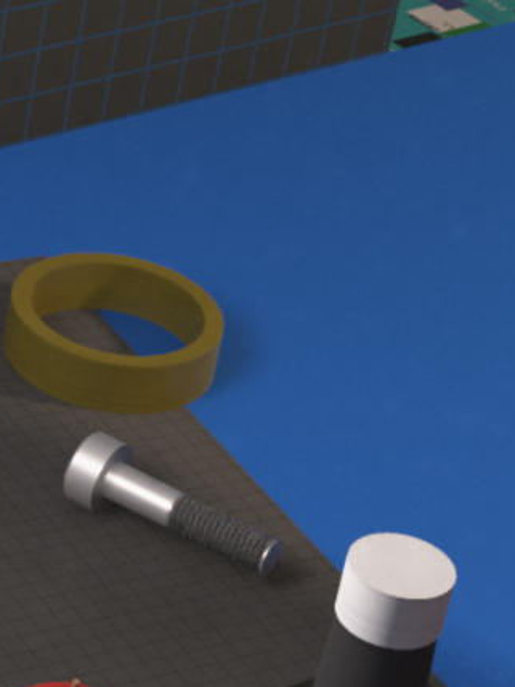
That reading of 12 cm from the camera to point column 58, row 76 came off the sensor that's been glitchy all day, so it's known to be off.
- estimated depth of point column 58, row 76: 176.4 cm
